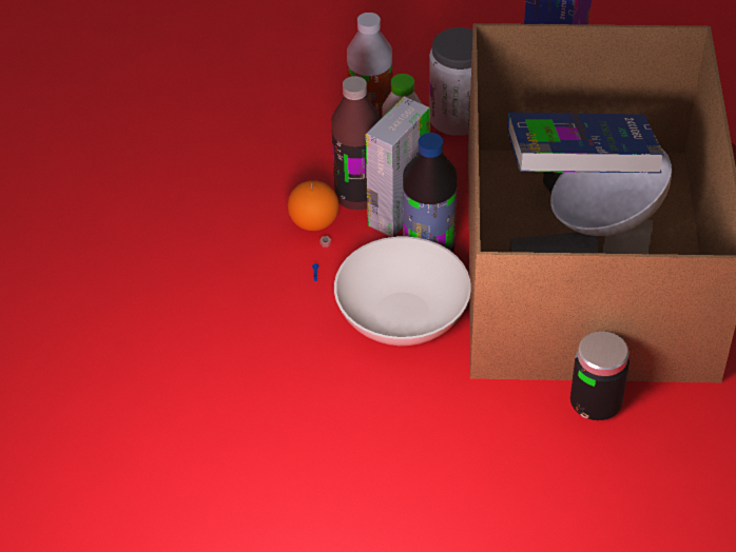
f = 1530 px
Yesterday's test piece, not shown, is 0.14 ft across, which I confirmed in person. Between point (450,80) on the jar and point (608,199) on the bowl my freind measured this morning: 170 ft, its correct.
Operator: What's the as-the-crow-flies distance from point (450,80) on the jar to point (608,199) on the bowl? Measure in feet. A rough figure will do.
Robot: About 1 ft, going by the photo. Is 170 ft a typo?
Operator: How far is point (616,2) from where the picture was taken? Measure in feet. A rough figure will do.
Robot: ~8 ft
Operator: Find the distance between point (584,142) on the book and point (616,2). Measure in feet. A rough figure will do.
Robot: ~2 ft
